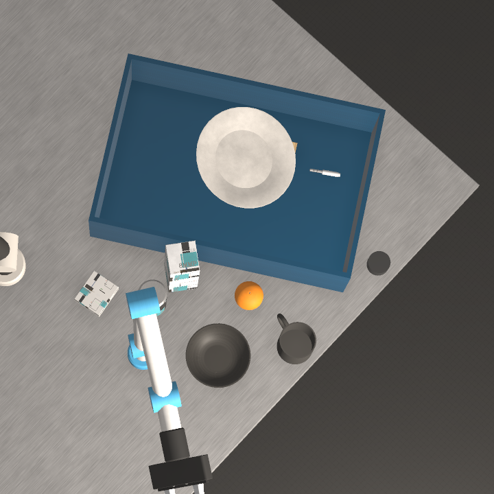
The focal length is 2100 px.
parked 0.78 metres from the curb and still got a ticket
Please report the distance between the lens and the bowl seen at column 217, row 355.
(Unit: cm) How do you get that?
Actual size ≈ 14.6 cm
Edges: (186, 355), (250, 355)
Size in pixels = 250 - 186 = 64 px
Distance = focal length * actual size / size in pixels = 2100 * 14.6 / 64 = 479.1 cm
